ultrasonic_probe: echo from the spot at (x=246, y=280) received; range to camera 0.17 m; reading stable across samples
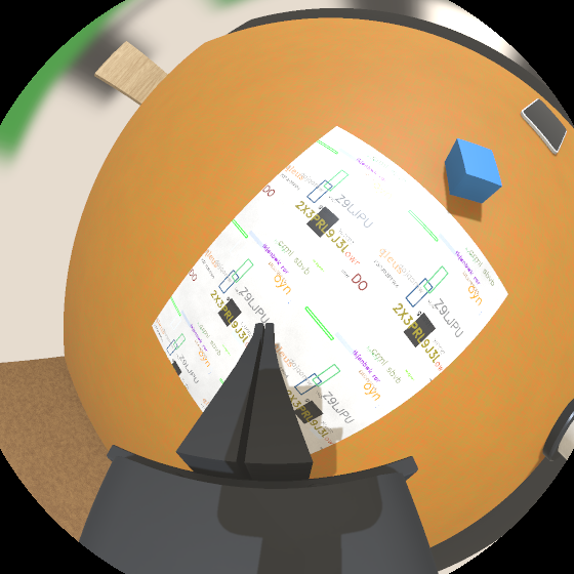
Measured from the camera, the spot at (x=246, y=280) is 0.17 m away.
